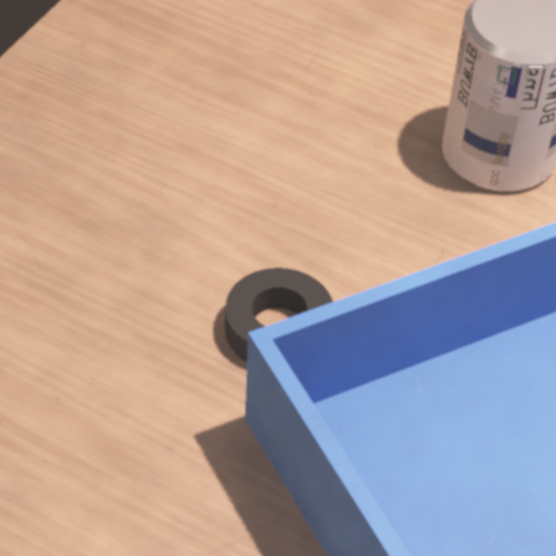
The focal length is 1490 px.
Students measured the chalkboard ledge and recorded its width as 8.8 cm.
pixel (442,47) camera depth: 105.1 cm
